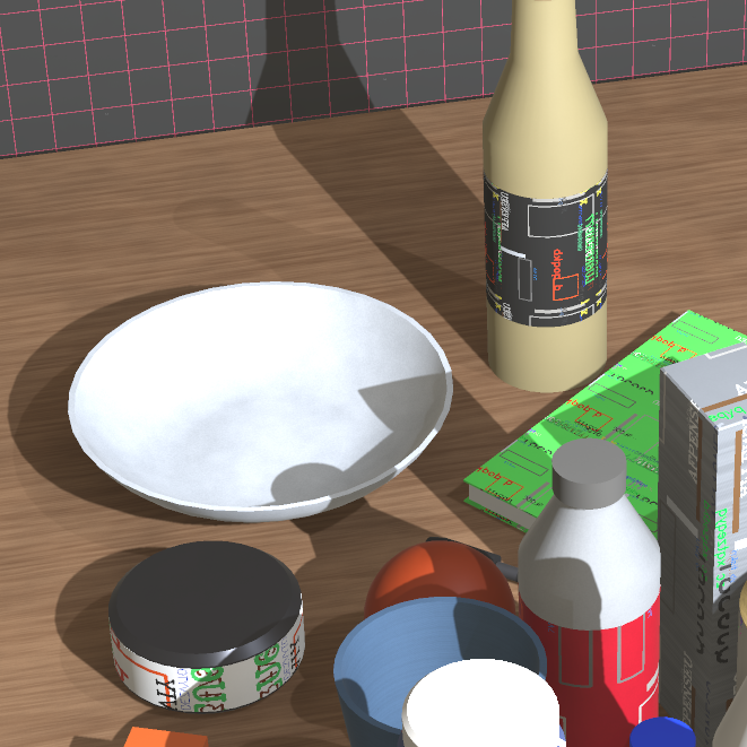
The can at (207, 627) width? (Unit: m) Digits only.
0.08
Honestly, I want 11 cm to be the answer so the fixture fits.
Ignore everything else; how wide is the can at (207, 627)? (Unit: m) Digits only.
0.08
